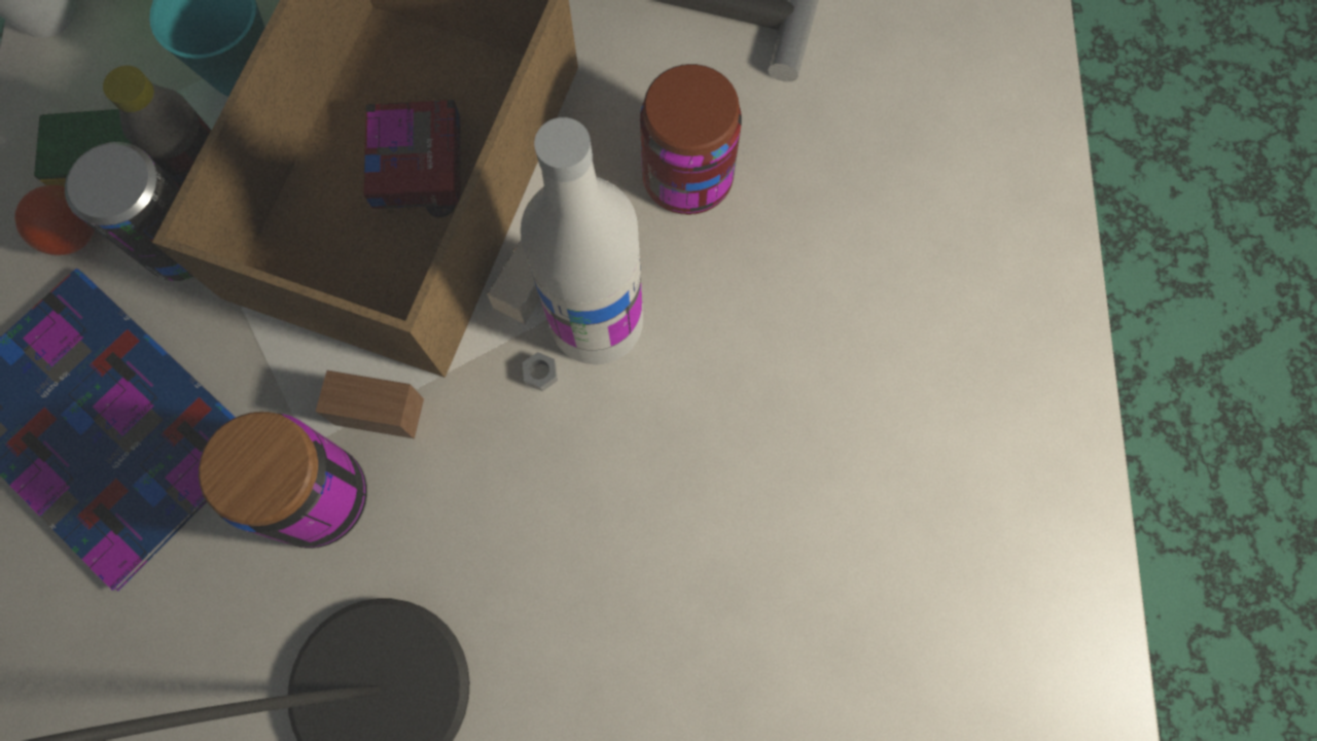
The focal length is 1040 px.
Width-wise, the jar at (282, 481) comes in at 8 cm.
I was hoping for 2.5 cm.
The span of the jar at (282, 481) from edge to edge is 8 cm.
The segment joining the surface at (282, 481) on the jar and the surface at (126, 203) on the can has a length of 24.3 cm.
